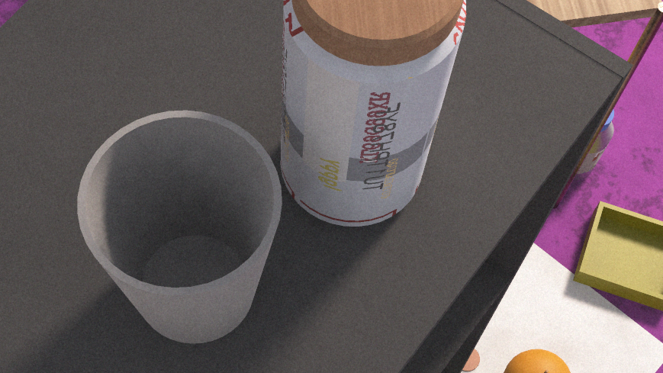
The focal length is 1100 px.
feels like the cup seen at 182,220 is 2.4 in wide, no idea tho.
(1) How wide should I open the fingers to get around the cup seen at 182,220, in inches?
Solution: 3
